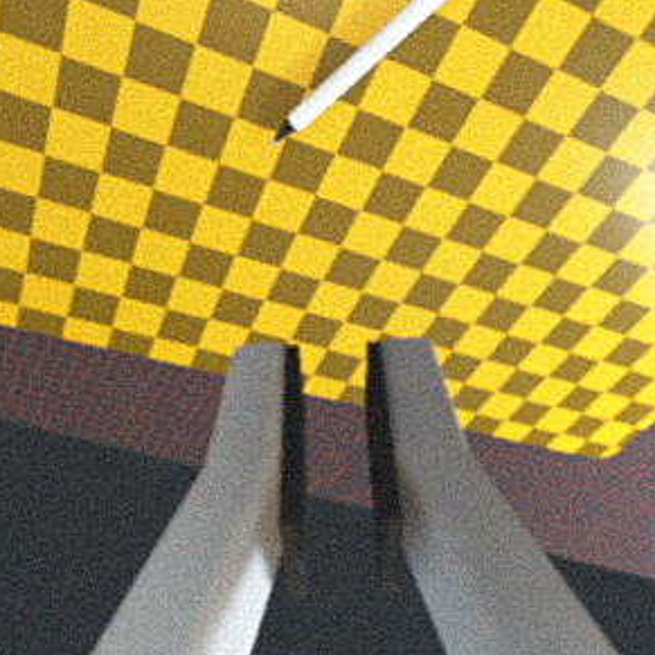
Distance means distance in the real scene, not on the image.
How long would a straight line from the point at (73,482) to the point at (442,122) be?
152 centimeters
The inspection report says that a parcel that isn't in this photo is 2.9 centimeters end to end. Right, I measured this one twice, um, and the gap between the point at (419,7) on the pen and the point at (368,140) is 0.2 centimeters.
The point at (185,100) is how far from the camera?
23.9 centimeters
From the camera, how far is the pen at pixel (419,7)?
21.1 centimeters
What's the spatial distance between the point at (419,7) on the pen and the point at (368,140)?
I think there's been a mix-up: it looks like 6 centimeters, not 0.2 centimeters.
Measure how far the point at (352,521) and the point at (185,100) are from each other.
164.8 centimeters
